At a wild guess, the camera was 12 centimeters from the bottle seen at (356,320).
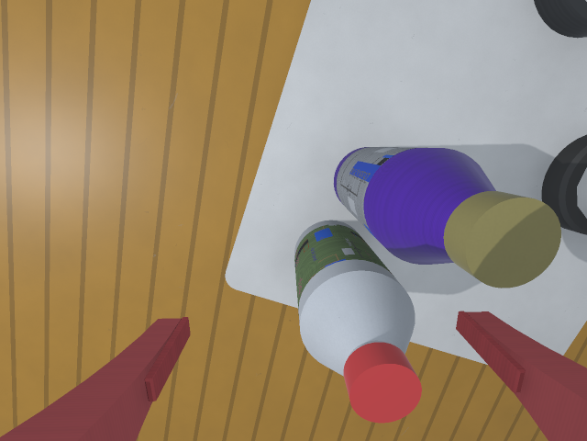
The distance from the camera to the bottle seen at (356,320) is 13.9 centimeters.
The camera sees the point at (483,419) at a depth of 33 centimeters.
